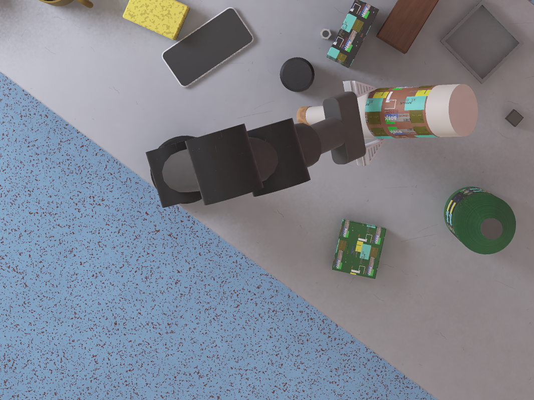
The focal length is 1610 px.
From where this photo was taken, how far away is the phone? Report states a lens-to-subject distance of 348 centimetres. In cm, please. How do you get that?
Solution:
Depth ≈ 348.0 cm (your figure)
Answer: 348.0 cm
